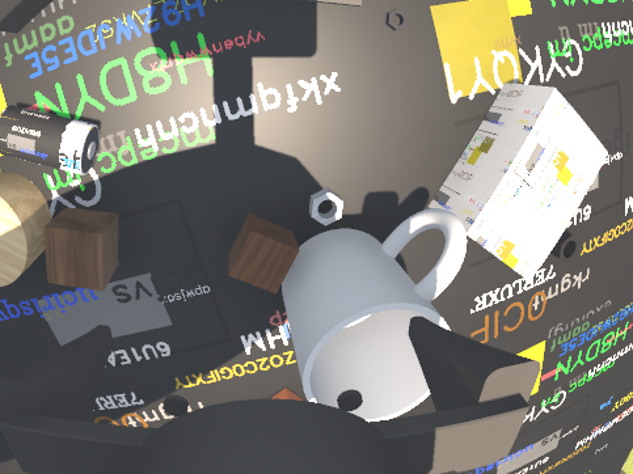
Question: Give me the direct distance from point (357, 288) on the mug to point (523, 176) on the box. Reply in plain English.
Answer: Around 10.2 centimeters, point to point.

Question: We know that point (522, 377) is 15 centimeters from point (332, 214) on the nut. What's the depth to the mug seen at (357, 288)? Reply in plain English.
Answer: The depth is 17.8 centimeters.

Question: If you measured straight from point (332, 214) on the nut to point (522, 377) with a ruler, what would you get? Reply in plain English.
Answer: I get 15 centimeters.

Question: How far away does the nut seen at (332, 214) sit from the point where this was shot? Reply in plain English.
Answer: It's 23 centimeters away.

